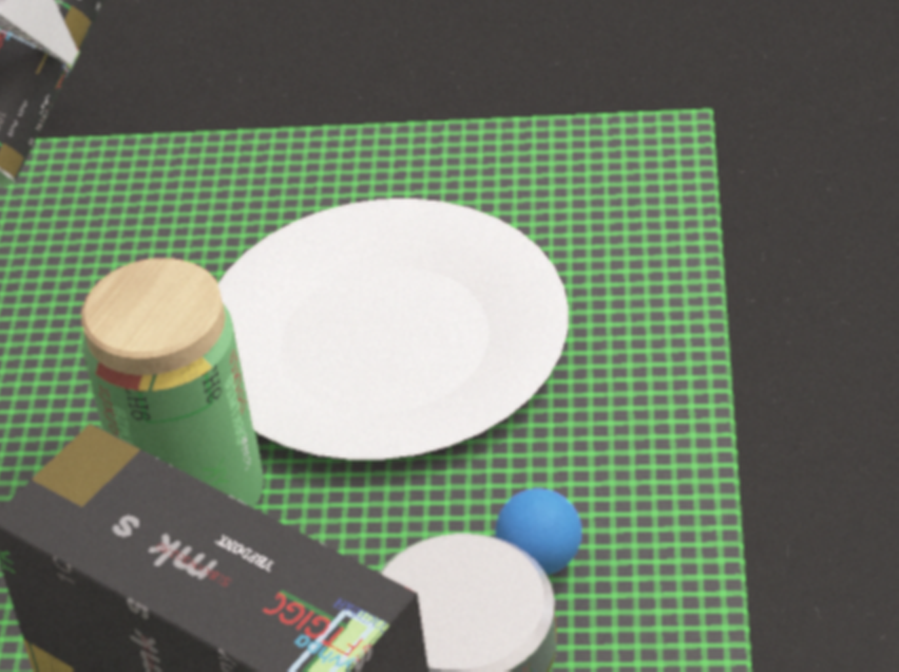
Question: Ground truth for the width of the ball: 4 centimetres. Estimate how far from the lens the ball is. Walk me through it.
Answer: True size = 4.0 cm, as given
Edges: (507, 501), (576, 551)
Size in the image = √((576 − 507)² + (551 − 501)²) = 85 px
Focal length ≈ 2520 px
Distance = focal length × true size ÷ size in the image = 2520 × 4.0 ÷ 85 = 118.6 cm
